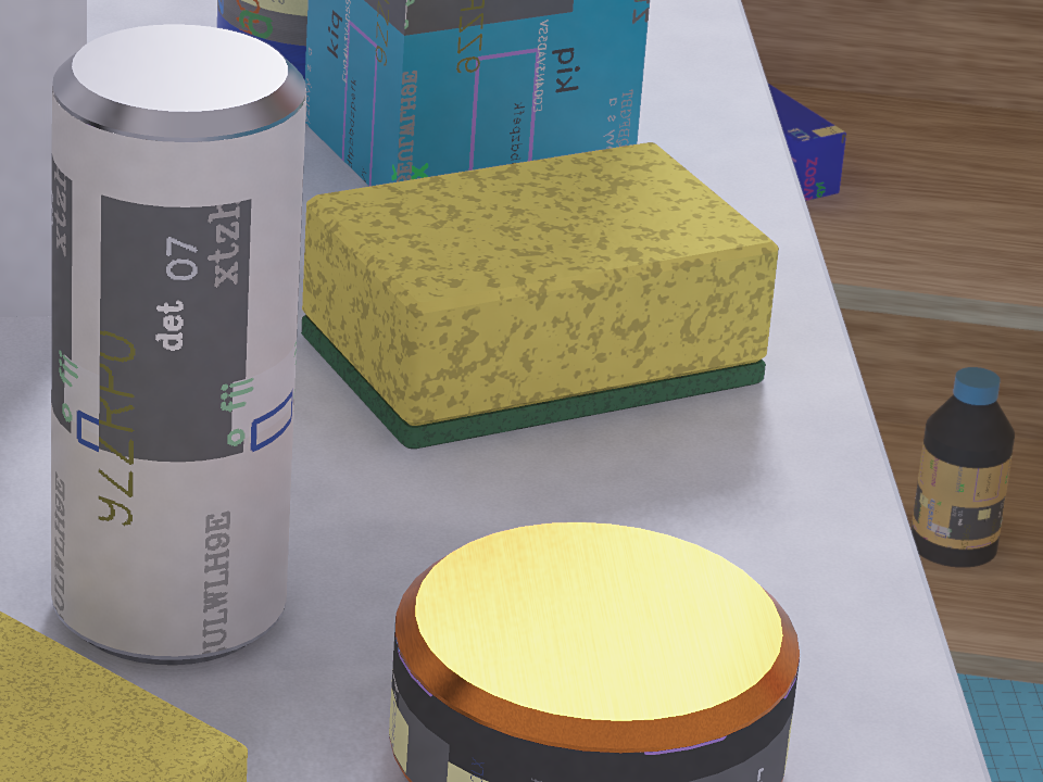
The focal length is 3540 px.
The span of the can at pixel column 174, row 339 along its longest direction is 5.5 in.
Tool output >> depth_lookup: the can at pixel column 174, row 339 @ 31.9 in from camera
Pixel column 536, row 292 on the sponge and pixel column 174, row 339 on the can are 6.5 in apart.
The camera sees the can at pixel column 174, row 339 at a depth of 31.9 in.
